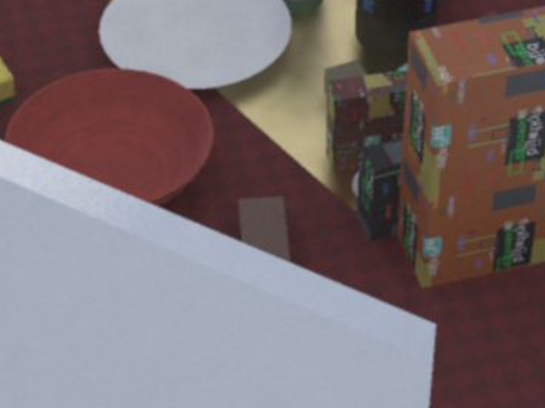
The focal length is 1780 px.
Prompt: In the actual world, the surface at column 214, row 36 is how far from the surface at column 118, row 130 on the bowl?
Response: 16 centimeters

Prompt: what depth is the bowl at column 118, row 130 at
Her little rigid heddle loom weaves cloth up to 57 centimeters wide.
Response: 156 centimeters

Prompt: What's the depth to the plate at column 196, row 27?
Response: 167 centimeters

